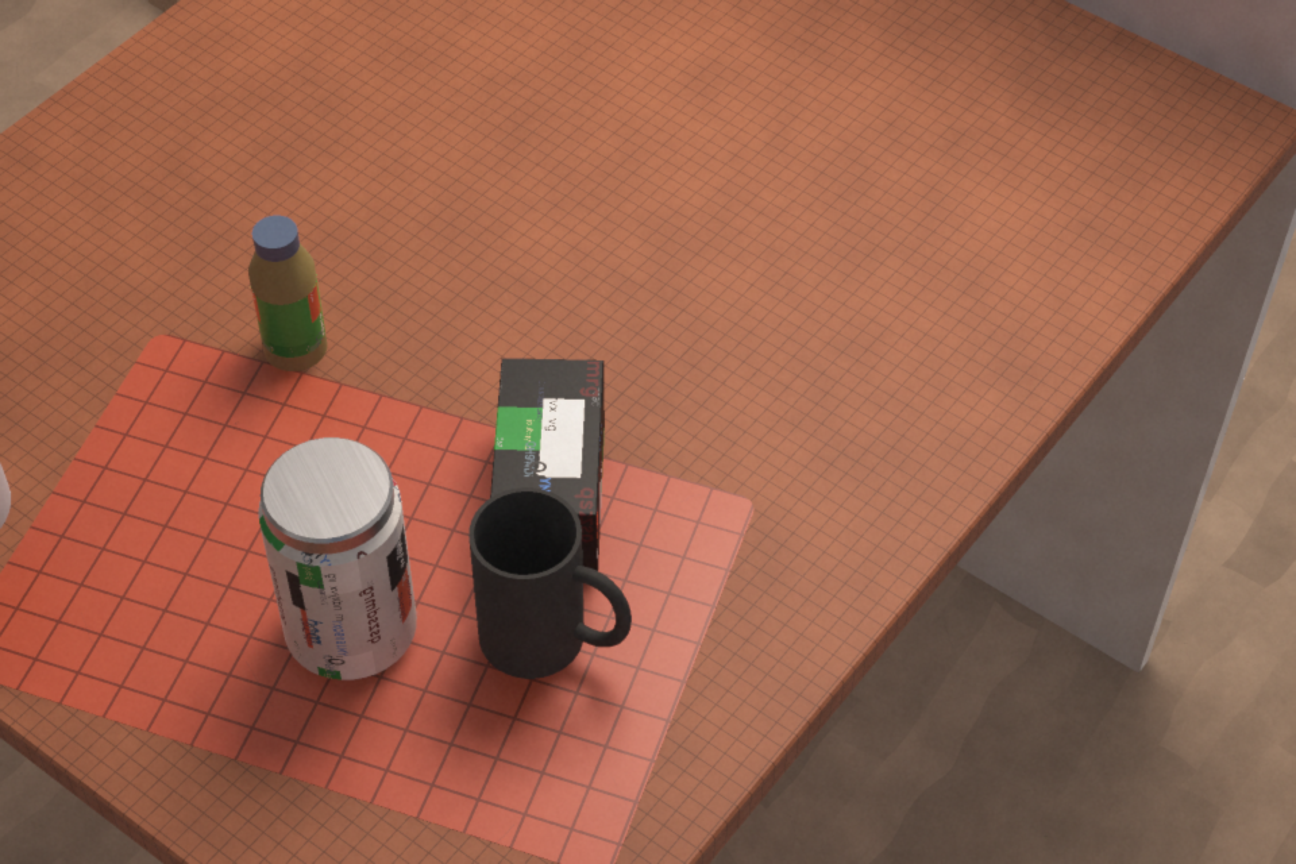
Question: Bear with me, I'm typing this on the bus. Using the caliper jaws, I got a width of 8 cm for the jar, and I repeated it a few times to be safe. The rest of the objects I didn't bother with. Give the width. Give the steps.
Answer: Real size = 8.0 cm (your figure)
So the width is 8.0 cm.
